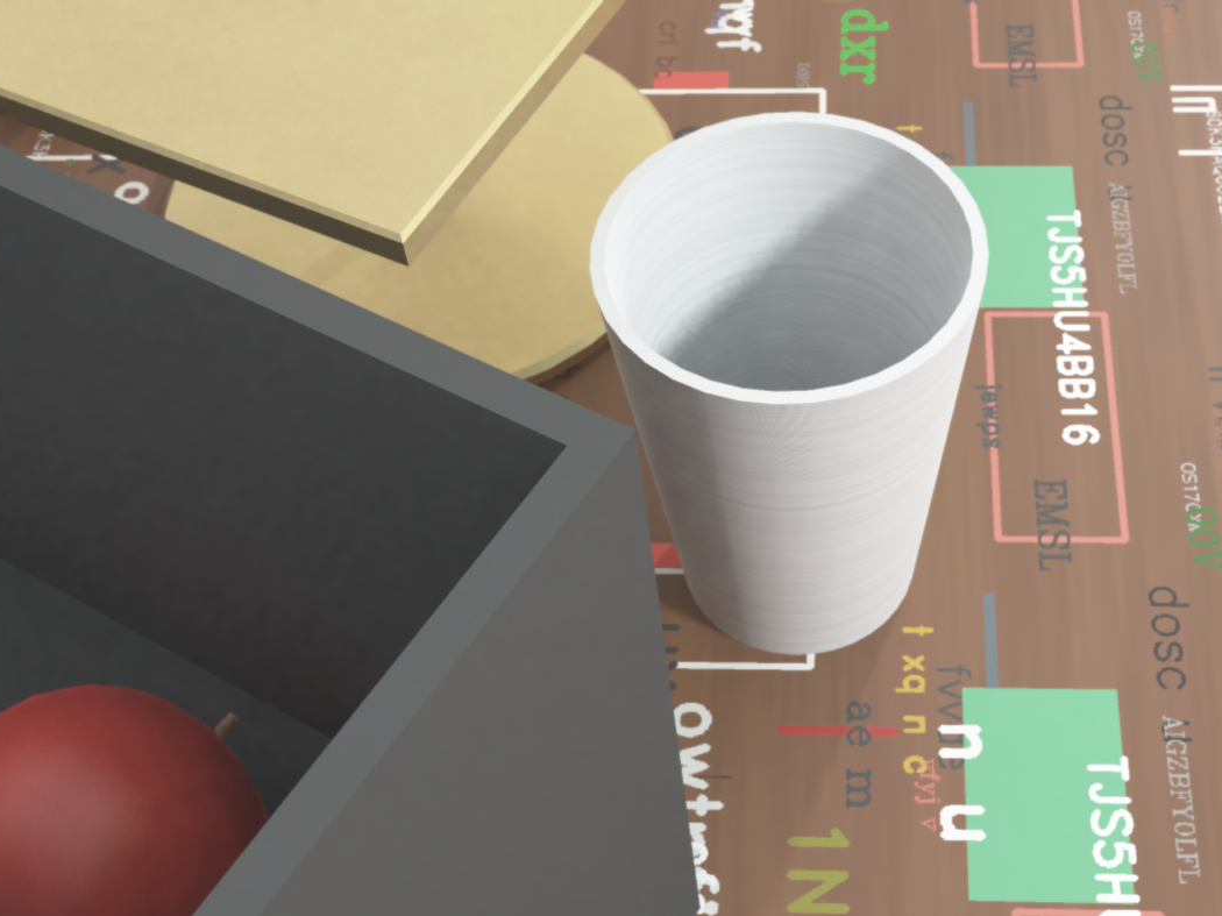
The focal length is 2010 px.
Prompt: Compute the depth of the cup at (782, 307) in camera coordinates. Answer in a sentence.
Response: It's about 18.6 inches away.

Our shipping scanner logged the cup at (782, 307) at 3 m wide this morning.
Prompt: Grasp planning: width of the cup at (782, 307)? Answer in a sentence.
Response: It looks closer to 3 inches, so I'd double-check that 3 m.

